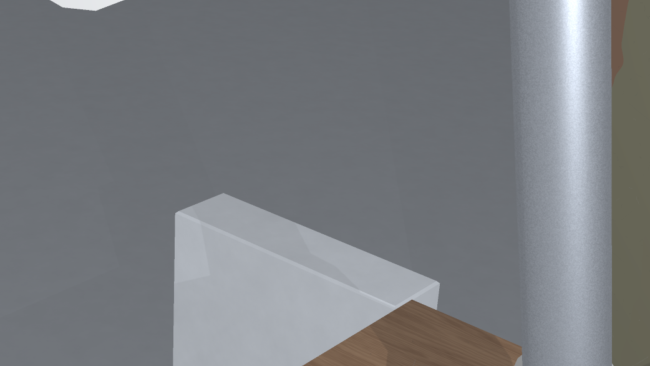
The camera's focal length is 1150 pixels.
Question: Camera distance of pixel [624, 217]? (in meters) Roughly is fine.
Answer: 1.27

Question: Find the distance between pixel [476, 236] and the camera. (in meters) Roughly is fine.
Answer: 2.95

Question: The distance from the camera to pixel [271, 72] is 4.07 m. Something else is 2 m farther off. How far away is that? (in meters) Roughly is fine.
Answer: 6.07

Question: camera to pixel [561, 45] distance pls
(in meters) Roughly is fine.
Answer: 0.61

